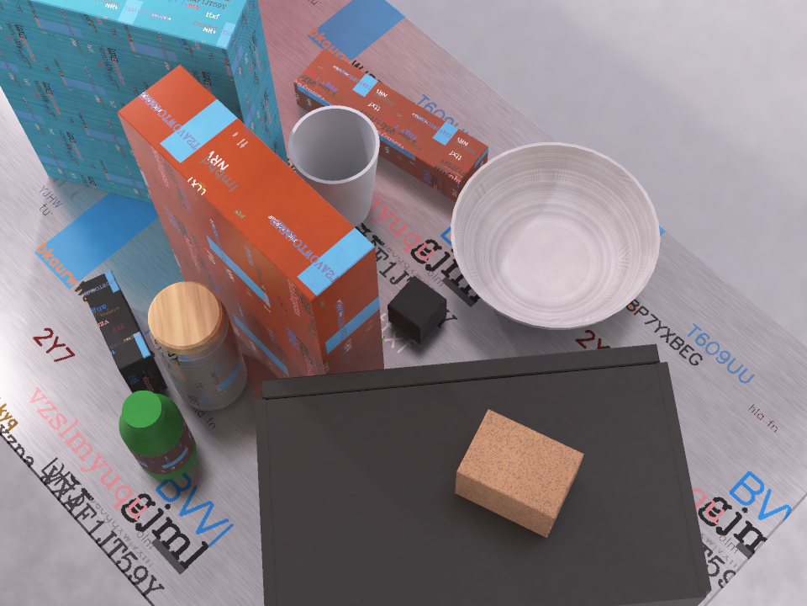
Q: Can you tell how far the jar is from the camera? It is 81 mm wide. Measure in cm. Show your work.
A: Physical size ≈ 8.1 cm (as stated)
Edge pixels: (163, 363), (232, 328)
Size in the image = √((232 - 163)² + (363 - 328)²) = 77 px
Focal length ≈ 1260 px
Distance = focal length · physical size / size in the image = 1260 · 8.1 / 77 = 132.5 cm
